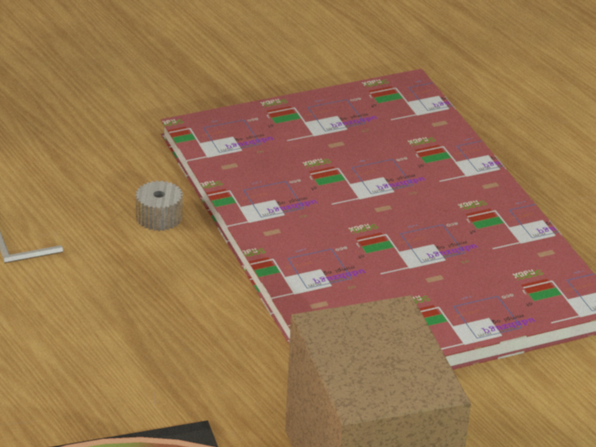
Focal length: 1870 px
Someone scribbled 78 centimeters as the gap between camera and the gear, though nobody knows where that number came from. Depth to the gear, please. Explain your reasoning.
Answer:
Actual span ~ 2.4 cm
Opposite edges: (135, 205), (182, 205)
Span in the image = 182 - 135 = 47 px
Distance = focal length * actual span / span in the image = 1870 * 2.4 / 47 = 95.5 cm
